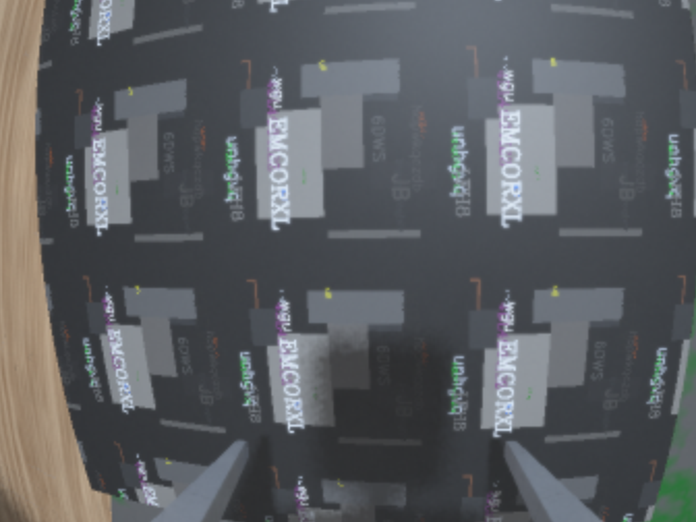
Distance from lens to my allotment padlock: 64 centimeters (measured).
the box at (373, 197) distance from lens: 12 centimeters
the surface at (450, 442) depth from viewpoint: 13 centimeters
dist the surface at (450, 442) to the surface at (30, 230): 20 centimeters
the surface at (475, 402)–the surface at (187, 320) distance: 9 centimeters
